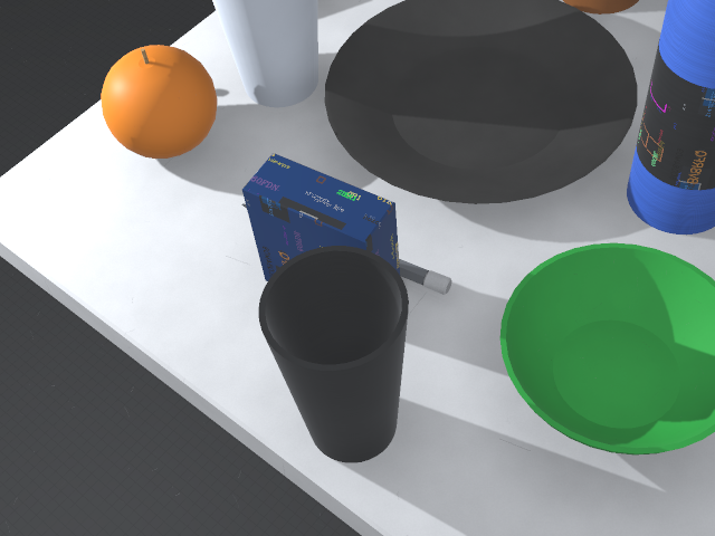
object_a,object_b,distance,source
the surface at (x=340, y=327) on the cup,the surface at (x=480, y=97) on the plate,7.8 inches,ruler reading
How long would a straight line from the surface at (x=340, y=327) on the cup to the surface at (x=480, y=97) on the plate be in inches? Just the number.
7.8

